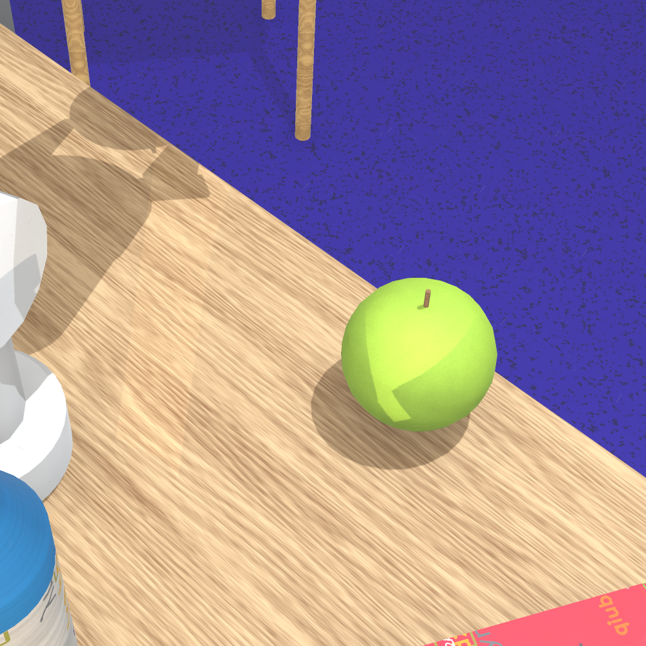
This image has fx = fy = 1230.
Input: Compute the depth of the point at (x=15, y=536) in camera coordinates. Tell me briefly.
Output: 42.5 cm or so.
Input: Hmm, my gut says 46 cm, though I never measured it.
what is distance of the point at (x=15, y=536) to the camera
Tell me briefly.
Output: About 42.5 cm.
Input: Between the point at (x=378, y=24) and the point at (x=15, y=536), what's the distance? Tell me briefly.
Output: Just about 215.9 cm.
